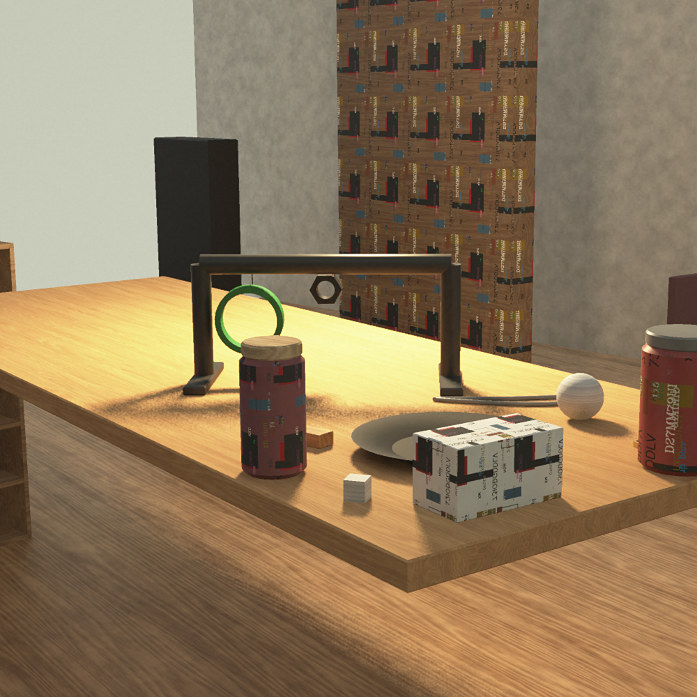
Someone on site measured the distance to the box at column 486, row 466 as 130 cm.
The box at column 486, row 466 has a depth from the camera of 130 cm.
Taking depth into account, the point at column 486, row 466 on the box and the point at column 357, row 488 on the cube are 14.7 cm apart.
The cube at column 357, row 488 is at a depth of 135.3 cm.
